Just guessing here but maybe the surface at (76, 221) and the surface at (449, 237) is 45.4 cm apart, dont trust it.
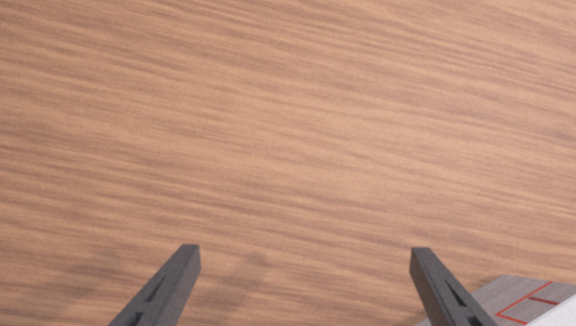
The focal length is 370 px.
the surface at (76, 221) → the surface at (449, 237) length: 17.2 cm
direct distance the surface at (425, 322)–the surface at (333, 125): 10.2 cm
